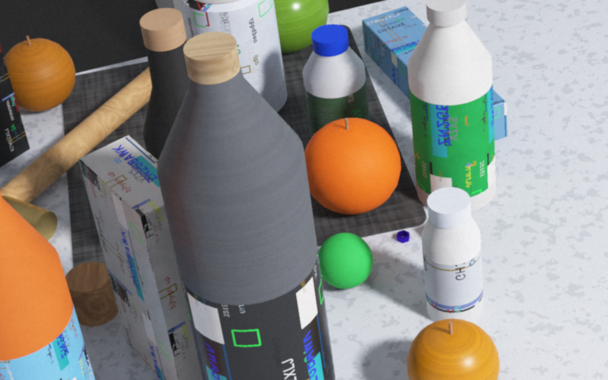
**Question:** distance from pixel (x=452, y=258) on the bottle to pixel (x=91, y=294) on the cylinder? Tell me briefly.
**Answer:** Straight line: 0.275m.

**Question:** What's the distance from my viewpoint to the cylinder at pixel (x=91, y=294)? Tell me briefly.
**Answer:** Its depth is about 1.035m.

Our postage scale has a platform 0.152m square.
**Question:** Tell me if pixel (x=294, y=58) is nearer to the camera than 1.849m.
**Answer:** Yes.

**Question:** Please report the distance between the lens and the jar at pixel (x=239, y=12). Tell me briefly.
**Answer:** It's about 1.167m away.

